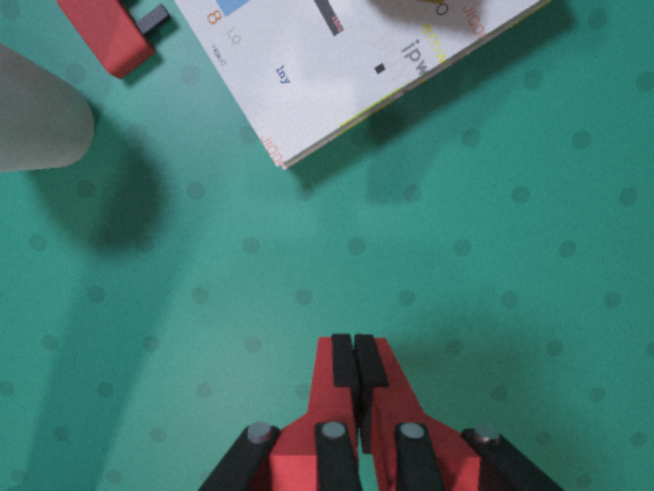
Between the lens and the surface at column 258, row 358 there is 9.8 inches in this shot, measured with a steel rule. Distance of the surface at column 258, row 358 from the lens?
9.8 inches.
